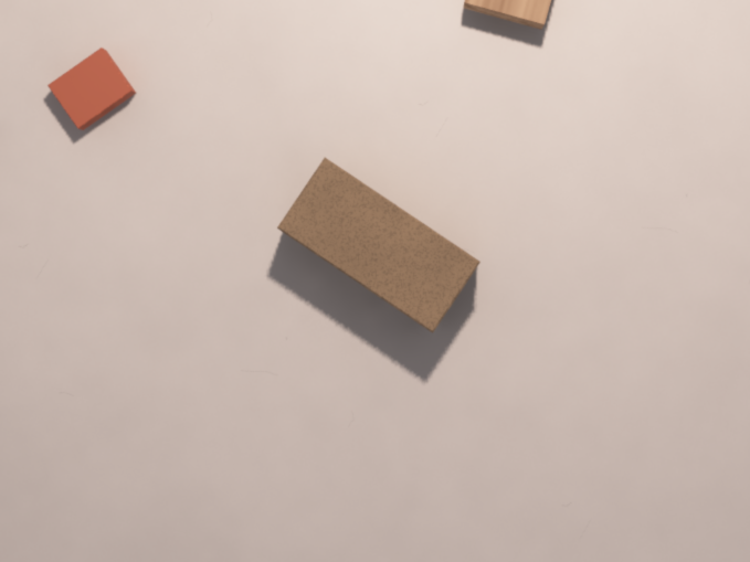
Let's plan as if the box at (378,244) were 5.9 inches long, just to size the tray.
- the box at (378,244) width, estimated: 1.5 inches
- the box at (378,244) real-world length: 3.2 inches
